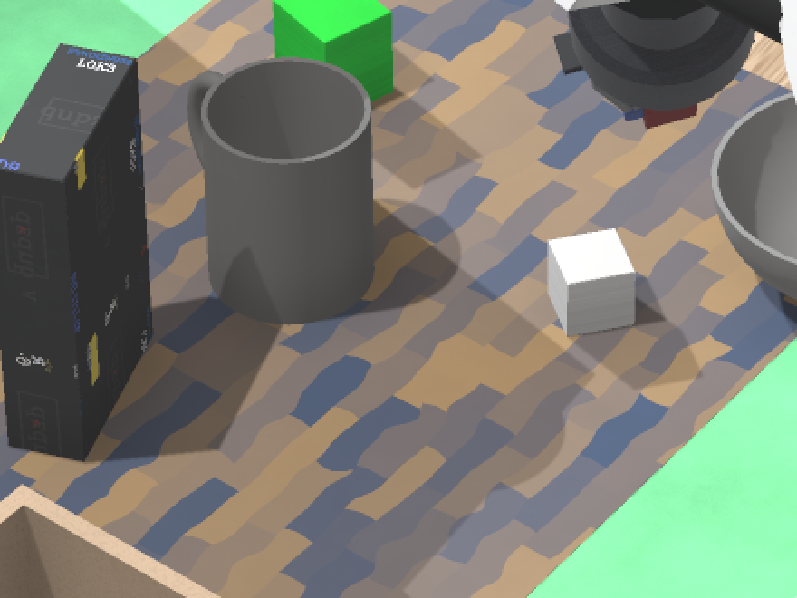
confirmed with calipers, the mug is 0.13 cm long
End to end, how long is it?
About 0.13m, going by the photo. Is 0.13 cm a typo?

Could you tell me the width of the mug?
approximately 0.08m

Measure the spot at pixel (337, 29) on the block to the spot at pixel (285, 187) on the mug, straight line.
approximately 0.17m

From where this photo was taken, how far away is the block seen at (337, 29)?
approximately 2.45m

